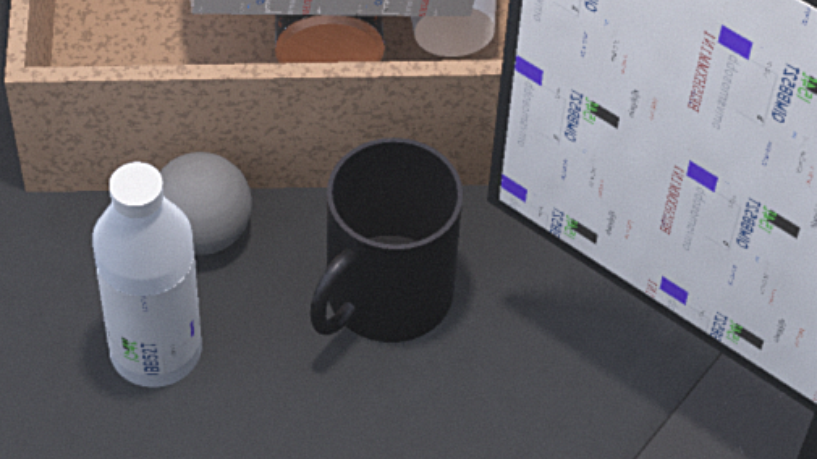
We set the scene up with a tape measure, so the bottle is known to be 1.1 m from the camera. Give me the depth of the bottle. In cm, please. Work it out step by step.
Distance ~ 110.0 cm (from the question)
Answer: 110.0 cm
